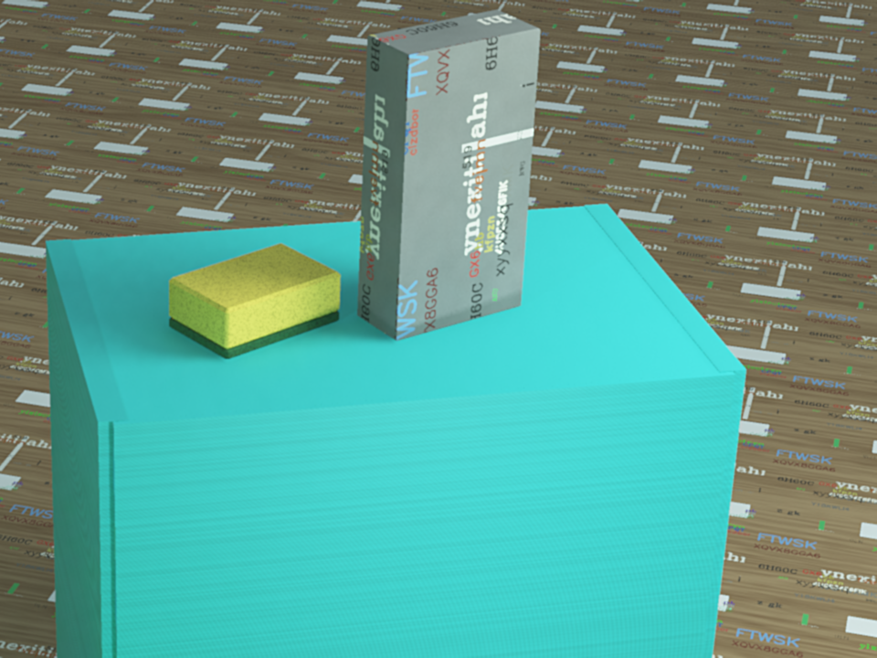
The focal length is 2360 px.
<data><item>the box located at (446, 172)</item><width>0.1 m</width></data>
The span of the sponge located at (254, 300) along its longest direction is 0.1 m.
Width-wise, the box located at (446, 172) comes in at 0.1 m.
